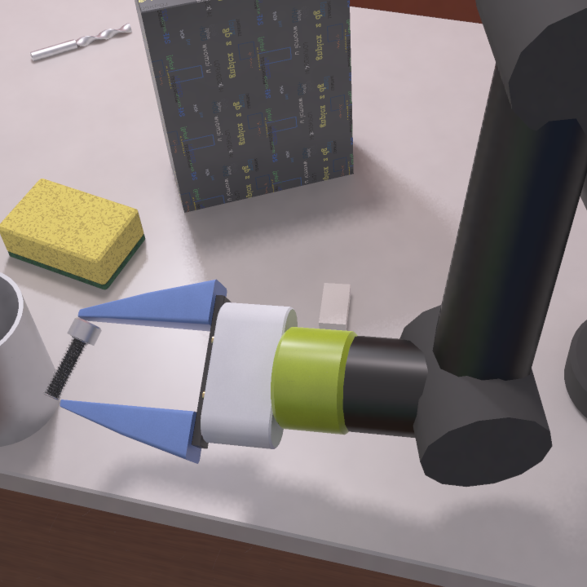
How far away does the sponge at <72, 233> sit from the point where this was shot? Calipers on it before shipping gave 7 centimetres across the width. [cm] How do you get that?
True size ≈ 7.0 cm (as stated)
Edge pixels: (57, 272), (85, 192)
Size in the image = √((85 - 57)² + (272 - 192)²) = 85 px
Focal length ≈ 990 px
Depth = focal length · true size / size in the image = 990 · 7.0 / 85 = 81.5 cm
